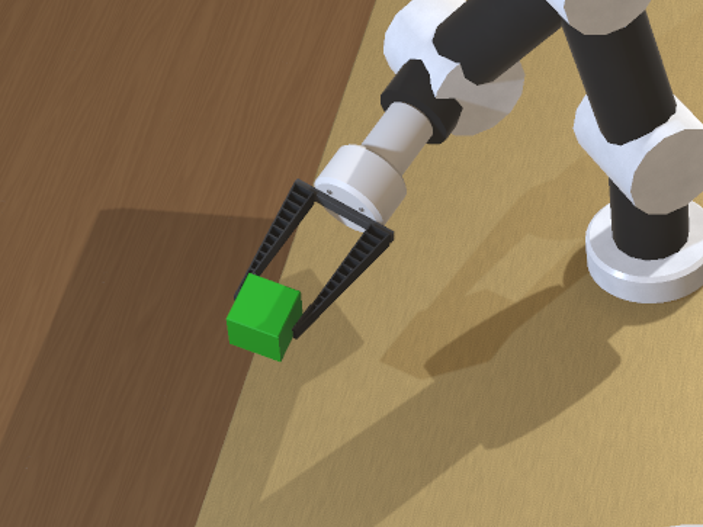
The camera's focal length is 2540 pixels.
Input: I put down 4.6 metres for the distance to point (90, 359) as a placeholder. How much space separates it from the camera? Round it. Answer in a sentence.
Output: That's 3.3 metres.
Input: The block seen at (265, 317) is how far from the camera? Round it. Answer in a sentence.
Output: I'd estimate 2.2 metres.
